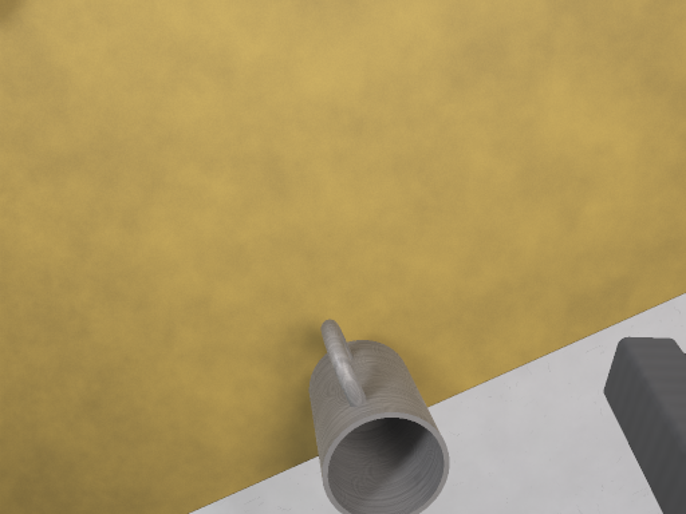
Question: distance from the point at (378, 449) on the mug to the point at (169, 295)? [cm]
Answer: 16 cm

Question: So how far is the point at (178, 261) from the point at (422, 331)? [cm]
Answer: 16 cm

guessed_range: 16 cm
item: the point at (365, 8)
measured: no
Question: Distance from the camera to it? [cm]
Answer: 35 cm

